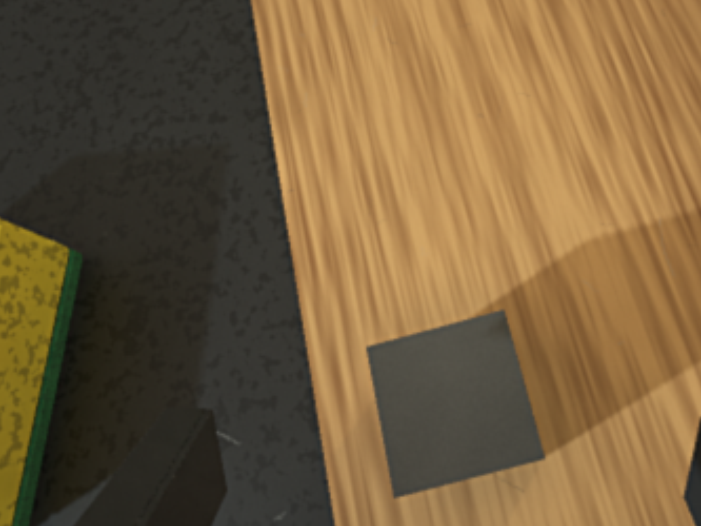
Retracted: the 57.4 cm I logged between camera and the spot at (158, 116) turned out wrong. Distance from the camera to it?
Roughly 26.1 cm
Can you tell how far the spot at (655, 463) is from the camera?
Roughly 16.8 cm
